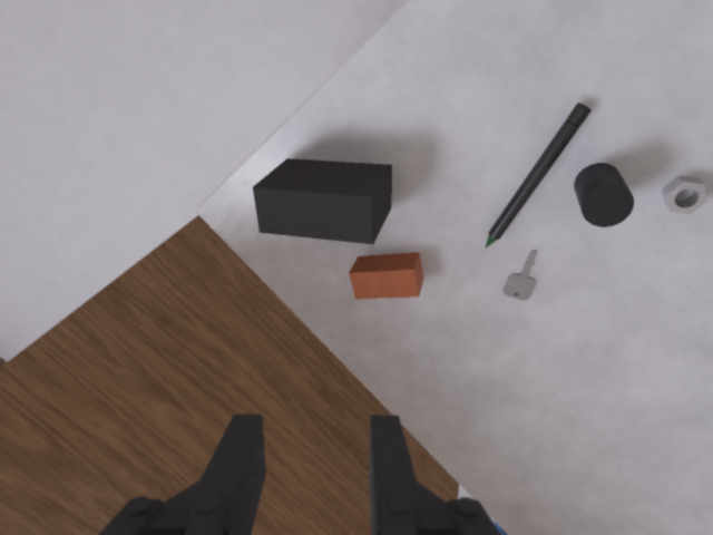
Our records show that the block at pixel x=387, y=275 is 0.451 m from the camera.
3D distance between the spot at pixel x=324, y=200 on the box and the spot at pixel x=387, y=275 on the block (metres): 0.112
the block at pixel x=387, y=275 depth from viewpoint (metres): 0.451
